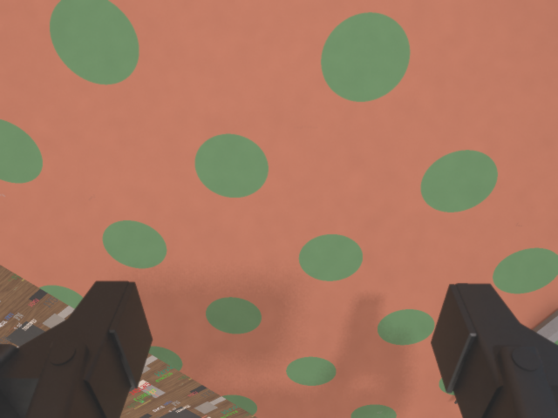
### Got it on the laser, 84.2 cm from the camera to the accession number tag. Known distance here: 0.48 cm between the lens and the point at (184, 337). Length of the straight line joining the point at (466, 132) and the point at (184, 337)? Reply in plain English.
They're about 14.4 cm apart.

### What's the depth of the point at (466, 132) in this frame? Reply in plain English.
12.7 cm from the camera.

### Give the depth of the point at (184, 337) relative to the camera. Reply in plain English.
Roughly 19.2 cm. The 0.48 cm figure must have the wrong number or unit.

